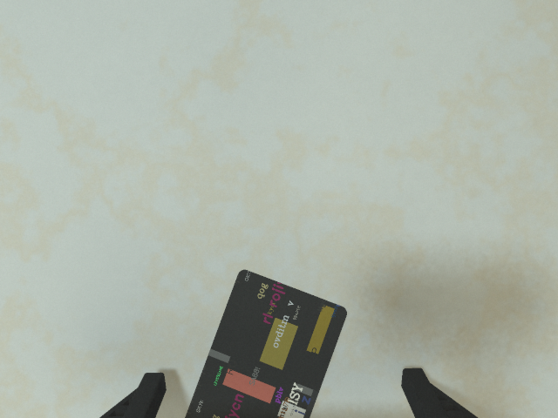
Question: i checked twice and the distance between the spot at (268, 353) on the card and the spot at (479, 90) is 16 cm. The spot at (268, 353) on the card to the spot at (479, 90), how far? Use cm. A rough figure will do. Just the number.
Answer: 16

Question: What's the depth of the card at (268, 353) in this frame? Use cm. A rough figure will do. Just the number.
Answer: 17

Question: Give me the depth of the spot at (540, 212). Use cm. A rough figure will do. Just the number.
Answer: 16

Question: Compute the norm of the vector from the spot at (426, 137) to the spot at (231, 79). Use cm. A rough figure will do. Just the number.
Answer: 10

